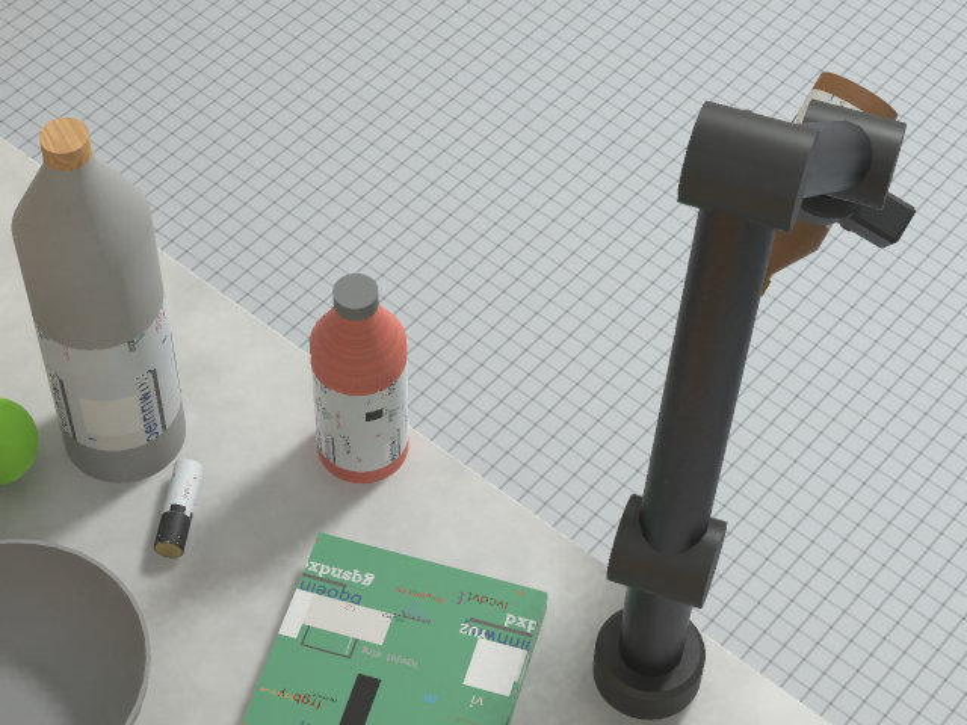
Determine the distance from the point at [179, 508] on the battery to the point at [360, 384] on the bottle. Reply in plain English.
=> approx 0.16 m
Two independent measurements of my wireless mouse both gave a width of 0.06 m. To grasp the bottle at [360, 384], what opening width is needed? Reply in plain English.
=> Roughly 0.06 m.
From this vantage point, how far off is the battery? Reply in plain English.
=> About 1.44 m.
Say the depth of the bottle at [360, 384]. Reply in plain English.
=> Roughly 1.39 m from the viewpoint.
